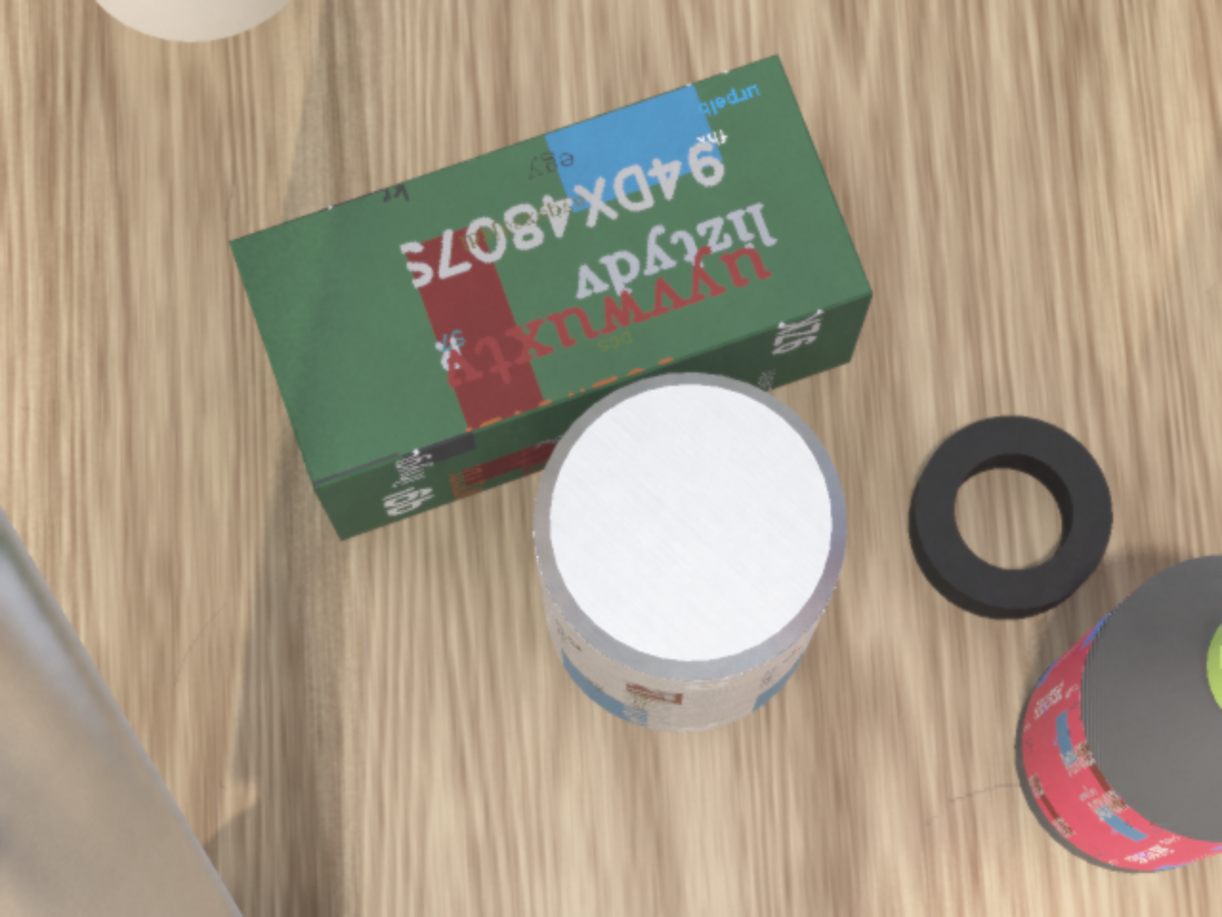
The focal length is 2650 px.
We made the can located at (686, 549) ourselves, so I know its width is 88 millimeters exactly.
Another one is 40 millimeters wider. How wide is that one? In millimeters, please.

That comes to 128 millimeters.

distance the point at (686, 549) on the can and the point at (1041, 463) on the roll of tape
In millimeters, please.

In the real scene, the point at (686, 549) on the can and the point at (1041, 463) on the roll of tape are separated by 172 millimeters, point to point.

